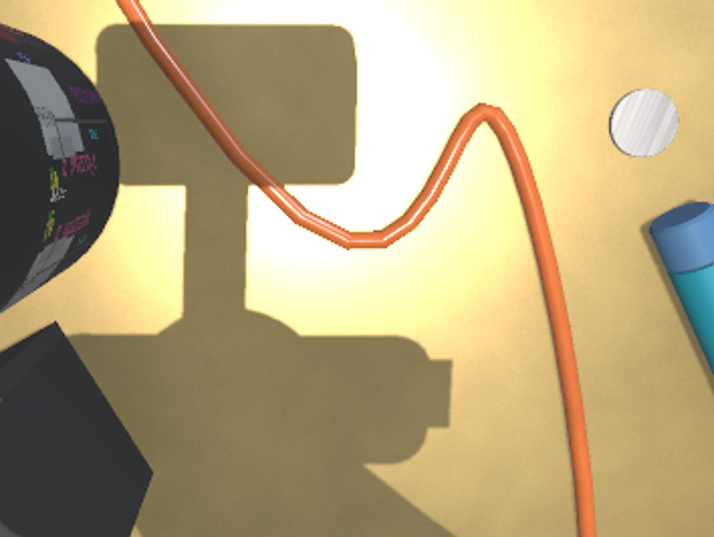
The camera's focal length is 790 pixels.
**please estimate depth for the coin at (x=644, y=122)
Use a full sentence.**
Along the camera's viewing axis, the coin at (x=644, y=122) is 0.234 m out.

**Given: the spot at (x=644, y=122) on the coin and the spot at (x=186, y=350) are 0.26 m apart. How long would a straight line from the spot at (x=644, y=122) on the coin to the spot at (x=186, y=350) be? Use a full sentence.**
A straight line from the spot at (x=644, y=122) on the coin to the spot at (x=186, y=350) would be 0.26 m long.

